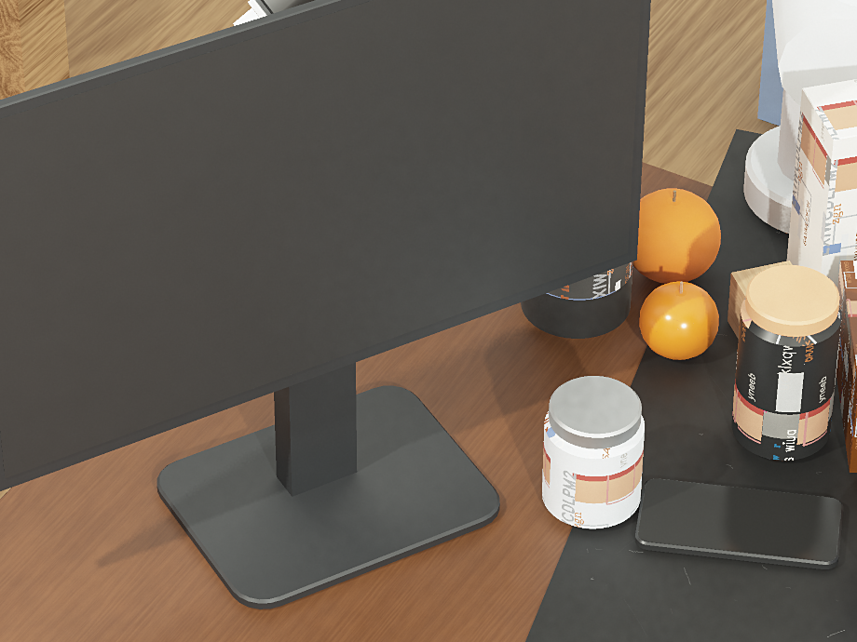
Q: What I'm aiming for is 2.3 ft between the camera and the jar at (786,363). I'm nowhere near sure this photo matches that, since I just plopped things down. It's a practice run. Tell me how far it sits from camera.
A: Around 8.7 ft.
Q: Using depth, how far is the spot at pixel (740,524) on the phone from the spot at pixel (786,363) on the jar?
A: Around 0.4 ft.
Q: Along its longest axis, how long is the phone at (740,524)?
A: Around 0.5 ft.
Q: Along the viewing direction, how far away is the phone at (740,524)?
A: Around 8.7 ft.
